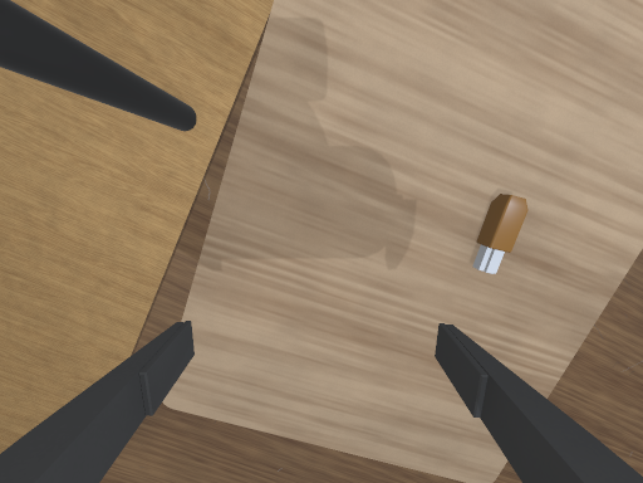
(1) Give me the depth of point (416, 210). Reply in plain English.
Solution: Estimated at 170 mm.
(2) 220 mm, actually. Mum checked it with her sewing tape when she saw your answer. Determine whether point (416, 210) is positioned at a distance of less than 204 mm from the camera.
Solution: No.
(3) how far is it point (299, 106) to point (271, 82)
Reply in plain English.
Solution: Straight line: 24 mm.
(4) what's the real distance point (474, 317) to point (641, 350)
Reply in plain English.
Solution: It comes to 173 mm.
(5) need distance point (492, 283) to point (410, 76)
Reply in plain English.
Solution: I get 179 mm.
